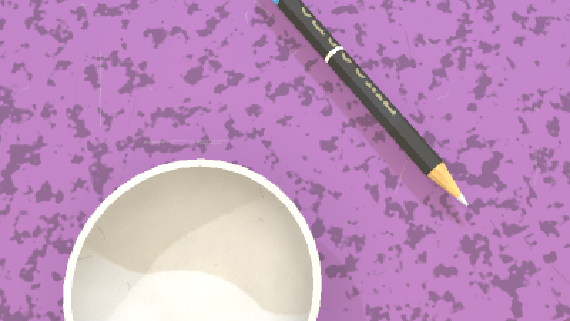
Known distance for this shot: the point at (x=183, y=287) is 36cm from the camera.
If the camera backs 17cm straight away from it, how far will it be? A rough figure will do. Going by the figure you gave, it's 53cm.
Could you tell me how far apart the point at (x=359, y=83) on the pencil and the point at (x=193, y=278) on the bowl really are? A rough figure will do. It comes to 14cm.
